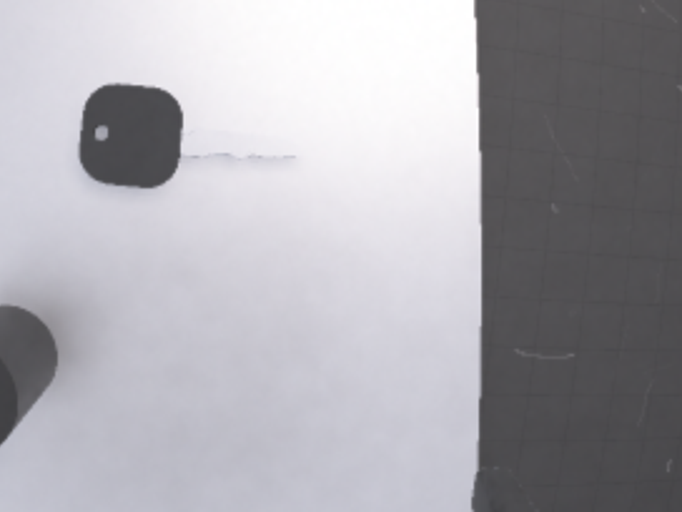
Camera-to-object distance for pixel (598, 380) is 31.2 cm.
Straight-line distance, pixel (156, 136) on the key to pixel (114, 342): 7.3 cm.
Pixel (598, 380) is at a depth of 31.2 cm.
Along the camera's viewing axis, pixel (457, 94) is 29.1 cm out.
